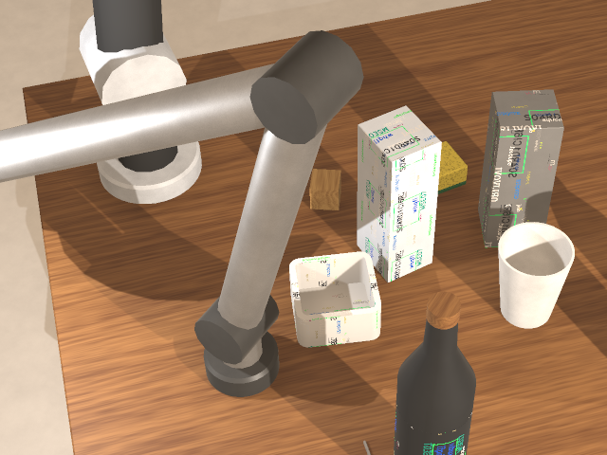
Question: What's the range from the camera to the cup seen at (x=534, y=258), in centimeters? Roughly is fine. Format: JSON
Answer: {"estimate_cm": 134}

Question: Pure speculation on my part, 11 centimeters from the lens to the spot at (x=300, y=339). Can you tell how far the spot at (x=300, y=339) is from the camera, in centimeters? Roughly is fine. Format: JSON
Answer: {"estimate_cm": 133}

